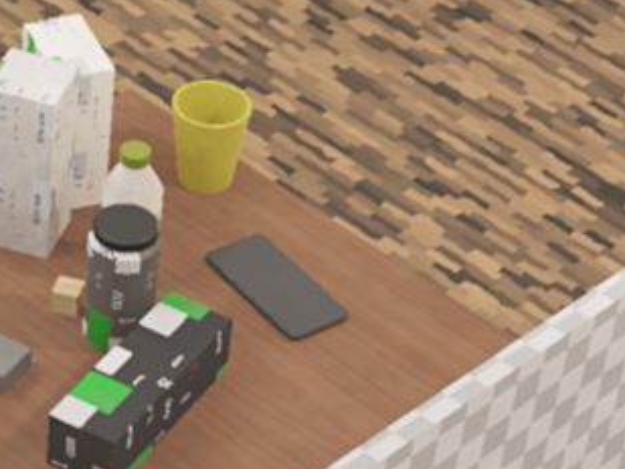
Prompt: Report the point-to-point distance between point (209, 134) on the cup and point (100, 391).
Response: Approx. 1.3 feet

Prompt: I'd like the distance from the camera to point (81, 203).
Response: Approx. 9.3 feet

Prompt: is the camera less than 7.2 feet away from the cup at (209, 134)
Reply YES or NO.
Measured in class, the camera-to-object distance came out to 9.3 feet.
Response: NO

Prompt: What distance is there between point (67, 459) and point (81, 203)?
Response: Approx. 1.3 feet

